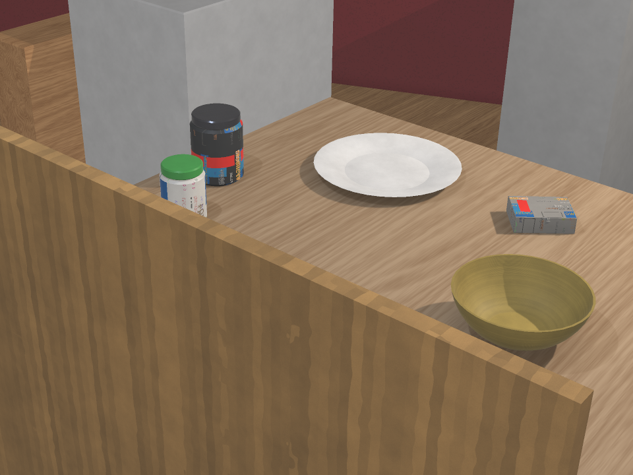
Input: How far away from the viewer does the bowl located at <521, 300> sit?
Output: 133.3 cm
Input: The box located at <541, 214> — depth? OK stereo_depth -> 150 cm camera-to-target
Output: 150 cm
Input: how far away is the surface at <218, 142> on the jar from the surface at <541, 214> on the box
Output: 52 cm
